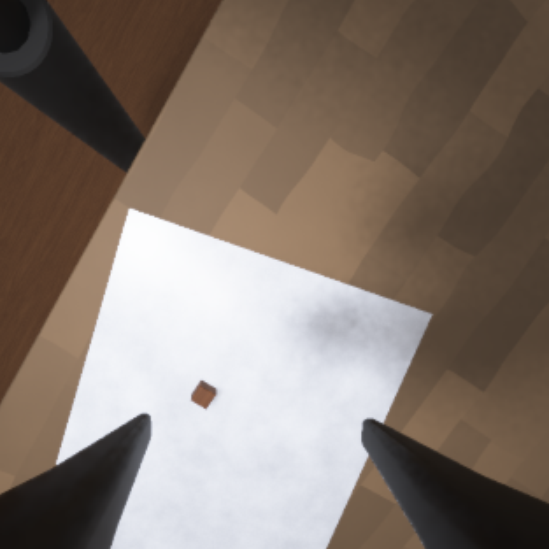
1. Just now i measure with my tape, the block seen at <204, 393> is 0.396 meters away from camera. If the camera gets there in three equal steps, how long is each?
0.132 meters
